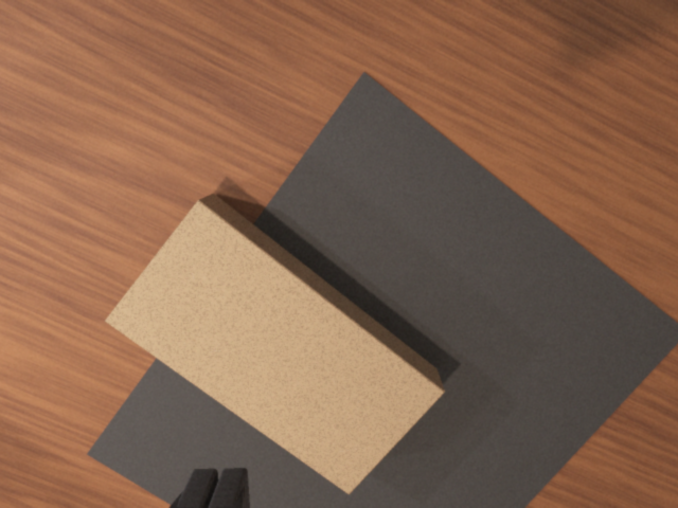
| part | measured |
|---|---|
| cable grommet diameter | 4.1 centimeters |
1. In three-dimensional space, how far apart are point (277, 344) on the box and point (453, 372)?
approx. 14.5 centimeters
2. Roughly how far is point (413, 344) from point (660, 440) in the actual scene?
approx. 22.5 centimeters
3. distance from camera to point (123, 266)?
approx. 41.3 centimeters
